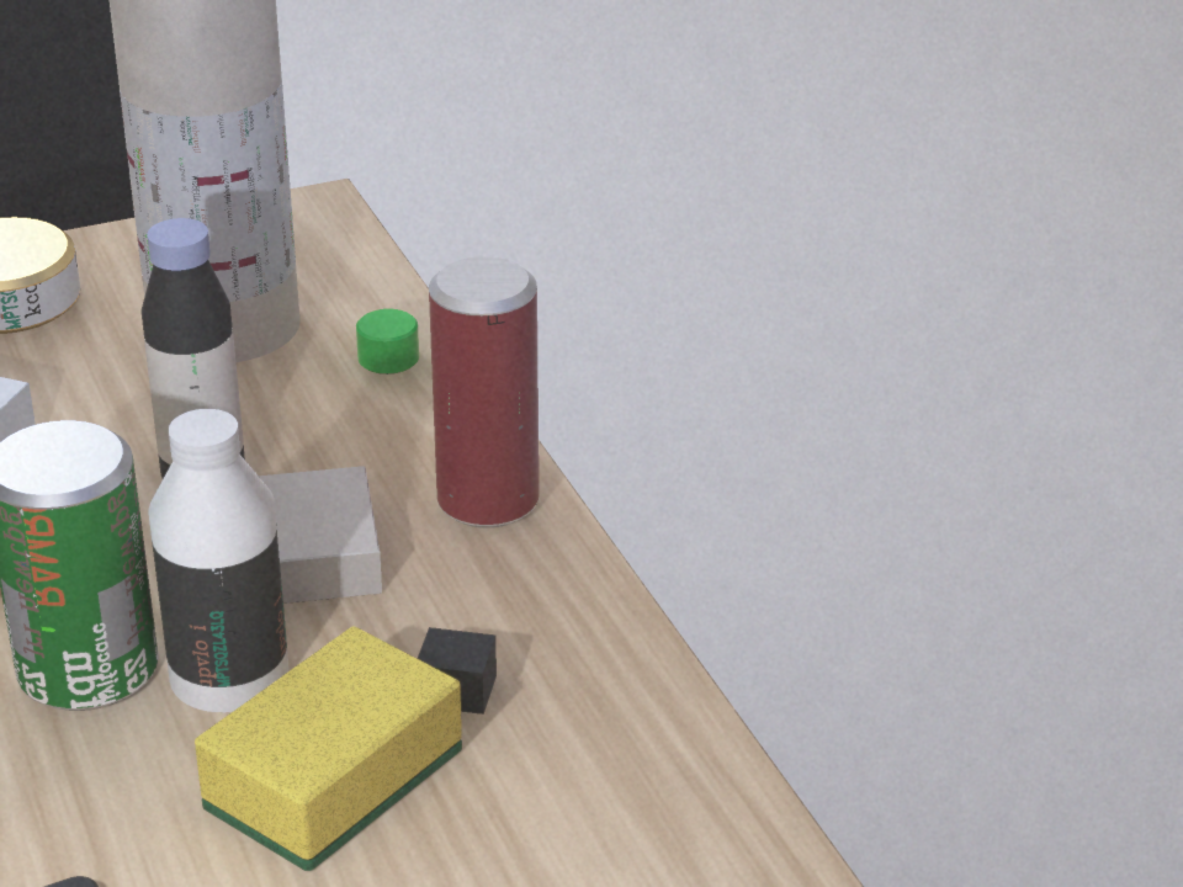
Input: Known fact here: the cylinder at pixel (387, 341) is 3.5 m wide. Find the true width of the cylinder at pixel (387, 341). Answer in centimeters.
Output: That 3.5 m doesn't fit this picture. I'd estimate 3.5cm.
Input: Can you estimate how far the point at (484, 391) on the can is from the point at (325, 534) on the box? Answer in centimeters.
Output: Around 10.5cm, point to point.
